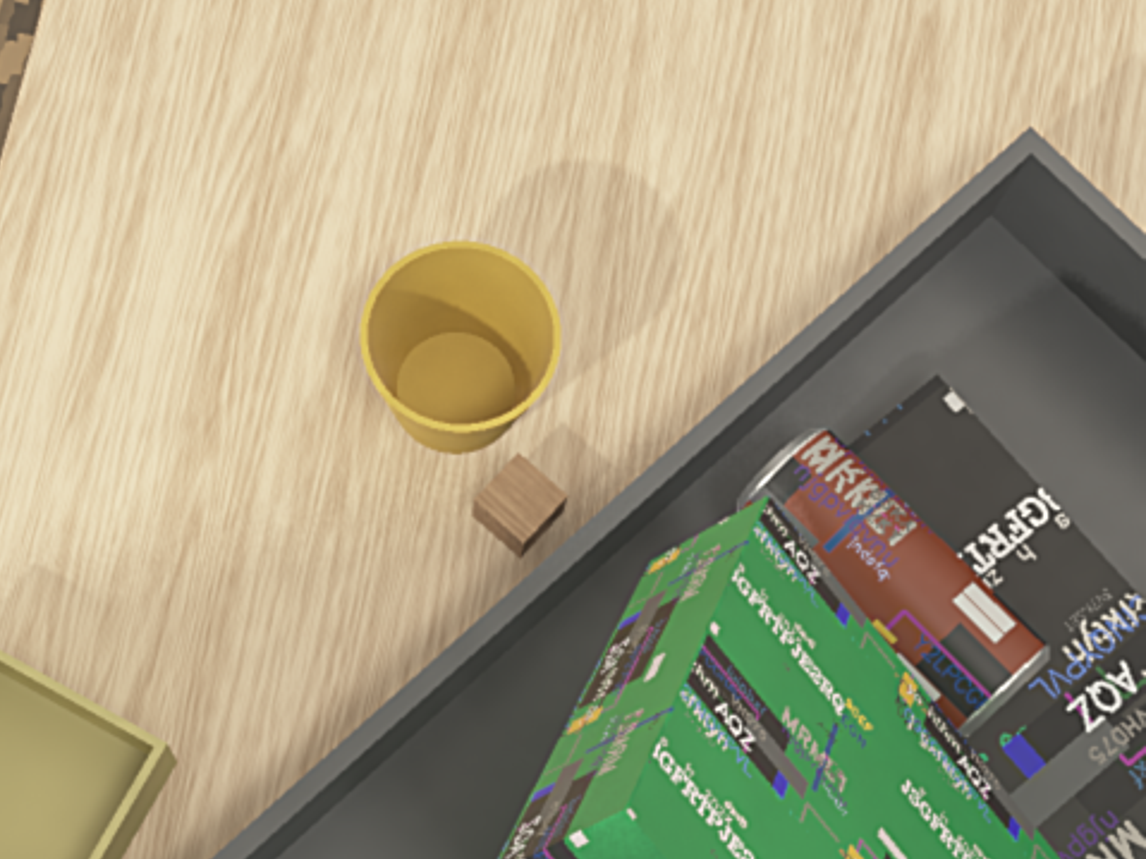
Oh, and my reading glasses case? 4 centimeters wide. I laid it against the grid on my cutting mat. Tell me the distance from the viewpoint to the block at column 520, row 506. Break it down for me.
Physical size ≈ 3.1 cm
Endpoints: (493, 481), (546, 529)
Size in the image = √((546 - 493)² + (529 - 481)²) = 72 px
Focal length ≈ 2380 px
Depth = focal length × physical size / size in the image = 2380 × 3.1 / 72 = 102.5 cm
